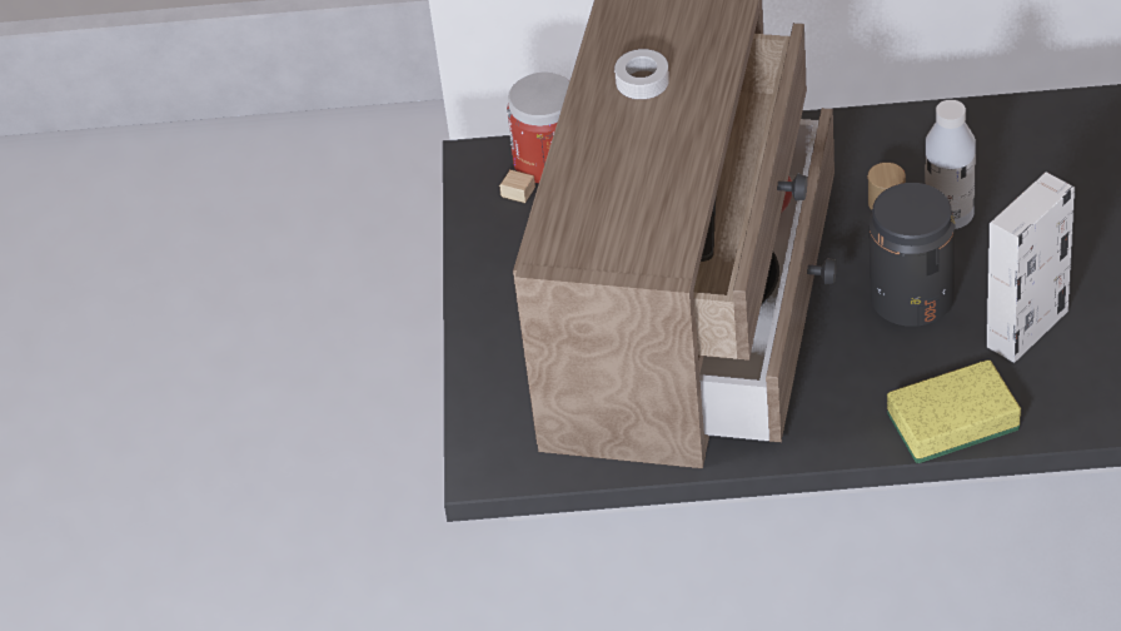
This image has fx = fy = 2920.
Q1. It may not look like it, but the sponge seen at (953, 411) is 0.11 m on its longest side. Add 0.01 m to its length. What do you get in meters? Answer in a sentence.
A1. It works out to 0.12 m.

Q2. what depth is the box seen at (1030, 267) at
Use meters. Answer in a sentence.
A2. It's 2.67 m away.

